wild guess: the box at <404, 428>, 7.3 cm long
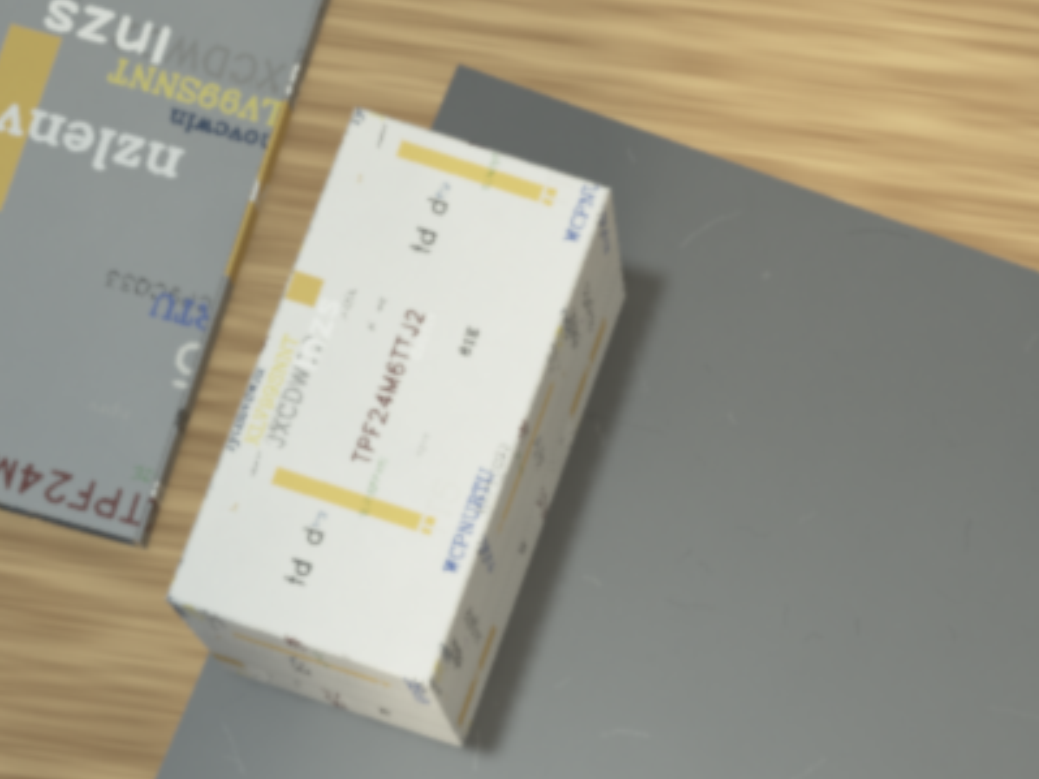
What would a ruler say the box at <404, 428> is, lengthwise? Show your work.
Distance ~ 66.7 cm
Edge pixels: (306, 695), (501, 153)
Size in the image = sqrt((501 - 306)**2 + (695 - 153)**2) = 576 px
Focal length ~ 2810 px
True size = distance * size in the image / focal length = 66.7 * 576 / 2810 = 13.7 cm
